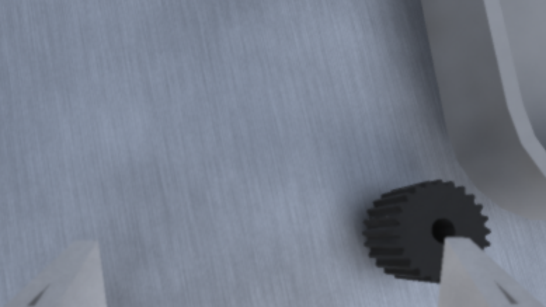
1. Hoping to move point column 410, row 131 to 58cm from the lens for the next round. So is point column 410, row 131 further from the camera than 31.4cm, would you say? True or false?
False
